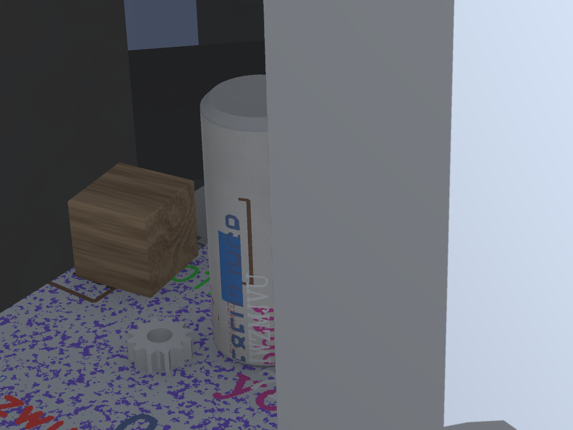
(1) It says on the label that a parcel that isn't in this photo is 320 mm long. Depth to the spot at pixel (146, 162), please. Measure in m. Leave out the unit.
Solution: 1.843
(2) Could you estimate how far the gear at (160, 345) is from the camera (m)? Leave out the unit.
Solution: 0.718
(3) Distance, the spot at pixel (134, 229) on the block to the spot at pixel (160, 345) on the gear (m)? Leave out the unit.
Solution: 0.069
